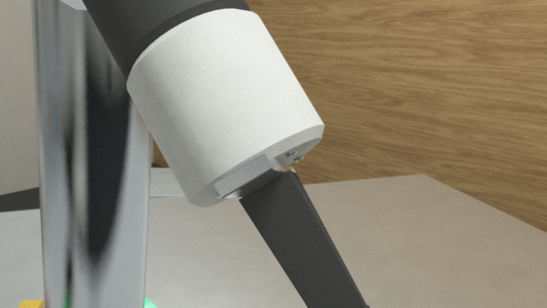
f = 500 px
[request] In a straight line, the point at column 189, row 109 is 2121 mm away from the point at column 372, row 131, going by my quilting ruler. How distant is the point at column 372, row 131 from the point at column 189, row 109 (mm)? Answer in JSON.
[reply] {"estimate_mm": 2121}
